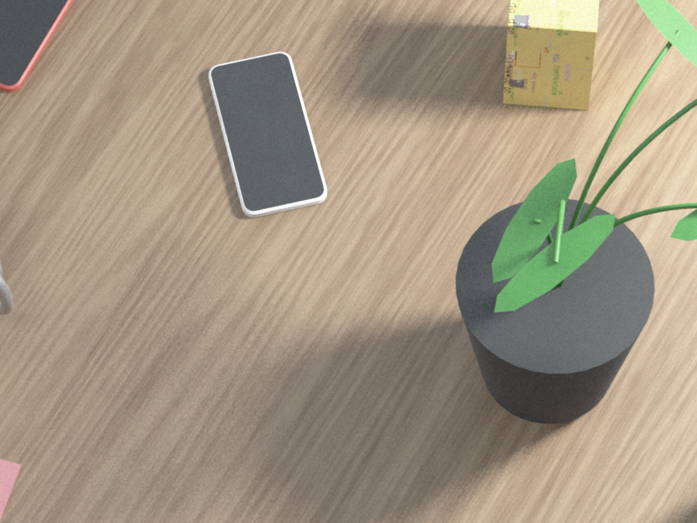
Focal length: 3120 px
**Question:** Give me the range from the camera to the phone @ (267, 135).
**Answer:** roughly 252 cm

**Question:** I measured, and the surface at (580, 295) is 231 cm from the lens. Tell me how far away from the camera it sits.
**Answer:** 231 cm

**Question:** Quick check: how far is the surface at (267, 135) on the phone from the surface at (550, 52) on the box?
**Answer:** roughly 24 cm

